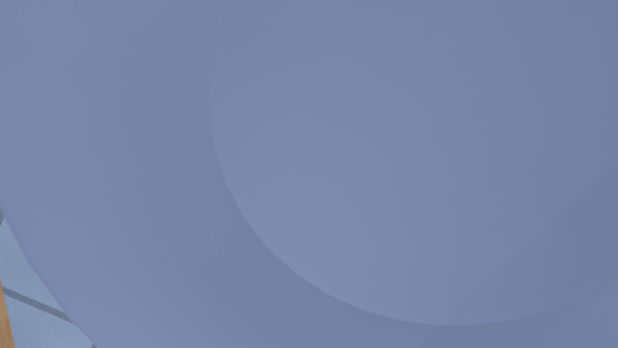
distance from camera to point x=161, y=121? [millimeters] 180
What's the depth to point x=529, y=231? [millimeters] 191
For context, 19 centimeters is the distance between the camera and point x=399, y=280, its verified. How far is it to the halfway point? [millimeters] 95
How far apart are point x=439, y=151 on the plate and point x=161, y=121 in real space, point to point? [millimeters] 70
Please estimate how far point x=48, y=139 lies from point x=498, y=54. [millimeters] 107
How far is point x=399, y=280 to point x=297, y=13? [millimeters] 81
